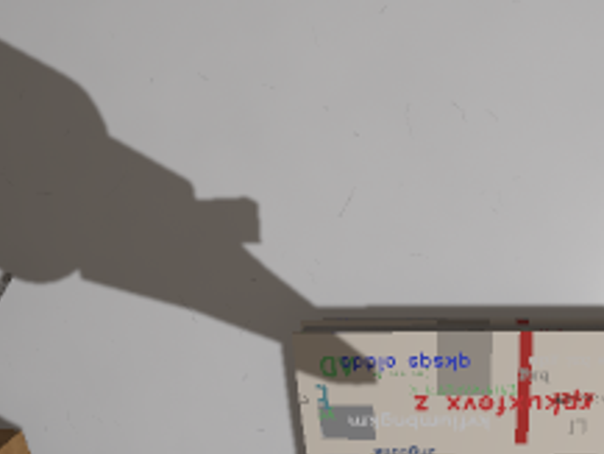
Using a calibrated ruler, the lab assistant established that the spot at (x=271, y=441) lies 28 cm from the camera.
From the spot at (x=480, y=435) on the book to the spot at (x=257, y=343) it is 11.2 cm.
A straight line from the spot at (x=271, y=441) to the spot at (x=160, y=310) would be 8.6 cm long.
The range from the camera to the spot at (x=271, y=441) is 28 cm.
